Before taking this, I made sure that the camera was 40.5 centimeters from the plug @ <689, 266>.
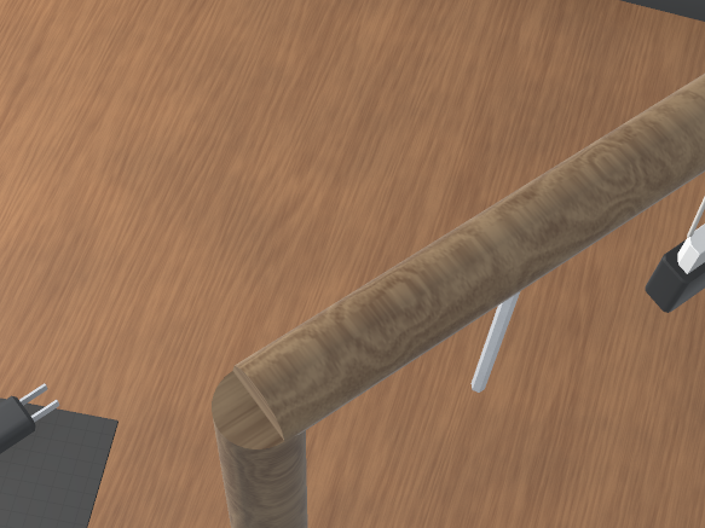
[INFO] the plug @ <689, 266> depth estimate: 40.5 centimeters
